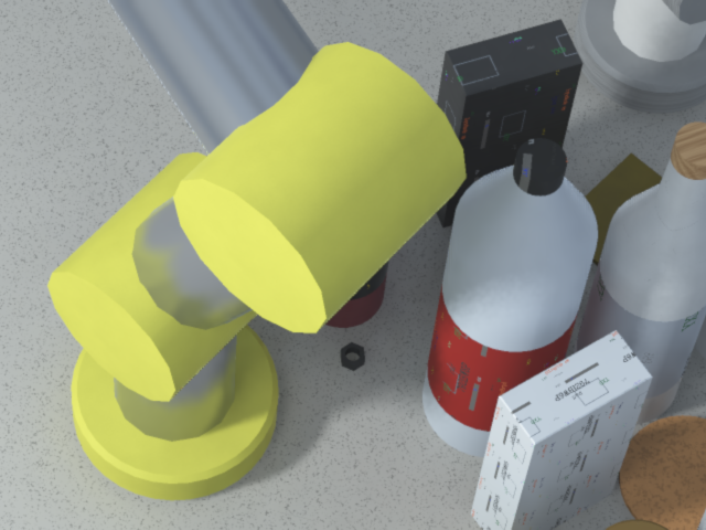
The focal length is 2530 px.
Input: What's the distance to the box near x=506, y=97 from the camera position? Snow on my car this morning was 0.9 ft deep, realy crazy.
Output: 5.5 ft.
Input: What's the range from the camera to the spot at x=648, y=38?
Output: 6 ft.
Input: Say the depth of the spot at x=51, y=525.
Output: 5.5 ft.
